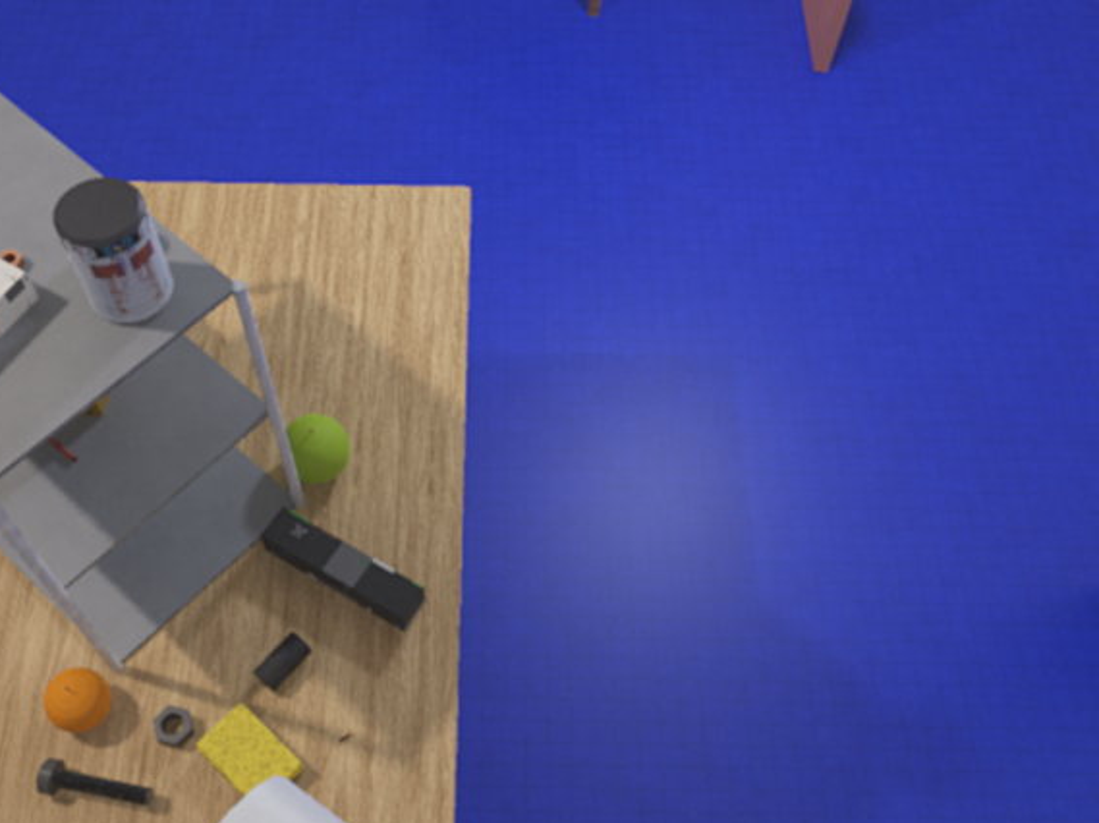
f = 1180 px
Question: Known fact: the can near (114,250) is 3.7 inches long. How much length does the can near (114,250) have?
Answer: 3.7 inches

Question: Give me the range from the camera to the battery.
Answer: 39 inches

